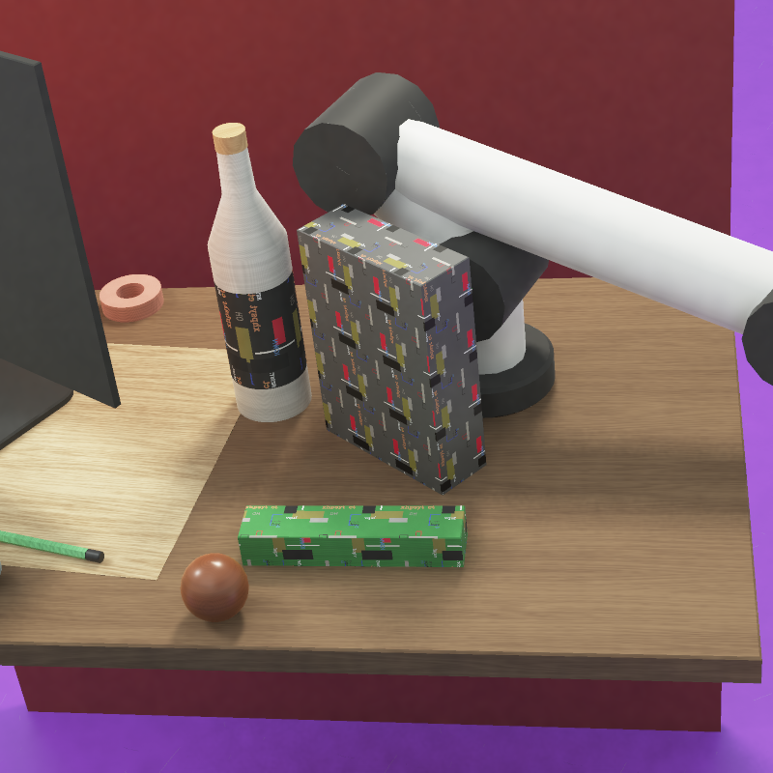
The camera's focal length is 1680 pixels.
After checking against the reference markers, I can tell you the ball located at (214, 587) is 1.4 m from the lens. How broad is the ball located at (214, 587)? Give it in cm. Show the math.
Distance ≈ 140.0 cm (as stated)
Endpoints: (190, 611), (239, 563)
Span in the image = √((239 − 190)² + (611 − 563)²) = 69 px
Real span = distance × span in the image / focal length = 140.0 × 69 / 1680 = 5.8 cm
